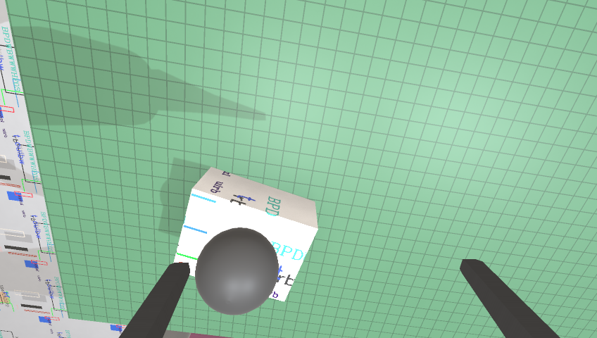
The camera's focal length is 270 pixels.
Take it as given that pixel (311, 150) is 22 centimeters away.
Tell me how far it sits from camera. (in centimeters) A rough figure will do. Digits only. 22
